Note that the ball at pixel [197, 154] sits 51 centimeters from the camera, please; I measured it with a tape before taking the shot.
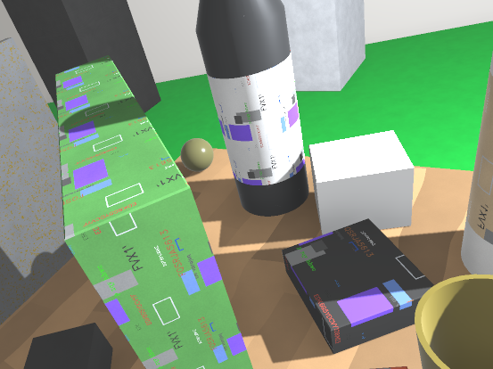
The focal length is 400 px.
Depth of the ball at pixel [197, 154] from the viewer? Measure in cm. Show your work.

Depth = 51.0 cm (from the question)
No estimate is needed, so the answer is 51.0 cm.
